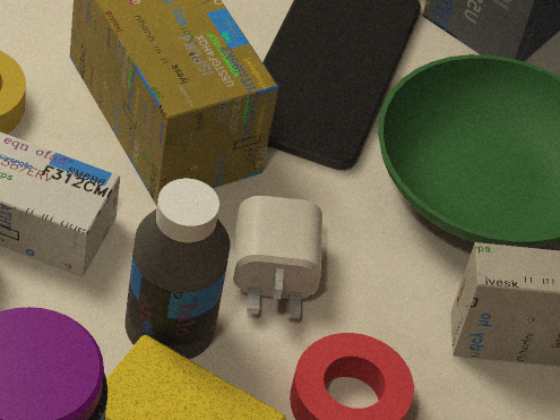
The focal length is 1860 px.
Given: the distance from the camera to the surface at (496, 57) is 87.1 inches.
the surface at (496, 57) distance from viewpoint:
87.1 inches.
